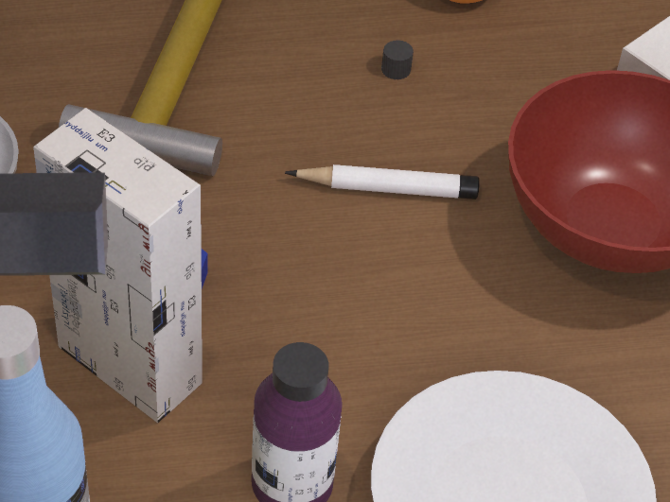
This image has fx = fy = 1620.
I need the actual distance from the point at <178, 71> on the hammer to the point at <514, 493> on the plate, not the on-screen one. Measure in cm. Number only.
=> 39
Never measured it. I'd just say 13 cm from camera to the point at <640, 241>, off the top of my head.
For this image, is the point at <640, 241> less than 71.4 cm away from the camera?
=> No
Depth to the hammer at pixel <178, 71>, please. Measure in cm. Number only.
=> 113.8
